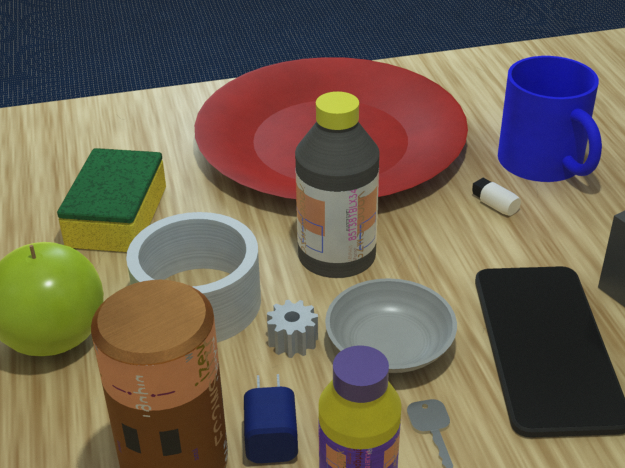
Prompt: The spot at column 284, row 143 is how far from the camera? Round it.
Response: 87 centimetres.

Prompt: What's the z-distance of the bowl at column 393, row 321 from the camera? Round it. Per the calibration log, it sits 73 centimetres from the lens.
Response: 73 centimetres.

